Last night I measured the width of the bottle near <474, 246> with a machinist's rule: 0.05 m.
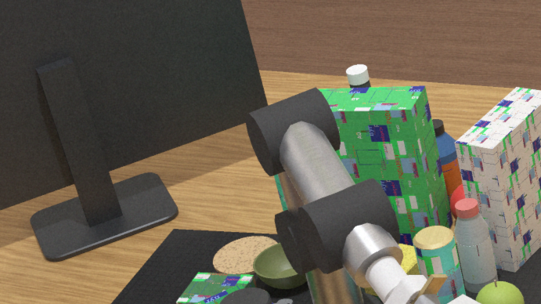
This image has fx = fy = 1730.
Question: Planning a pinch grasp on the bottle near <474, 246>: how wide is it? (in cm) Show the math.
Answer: True span ≈ 5.0 cm (given)
Answer: 5.0 cm
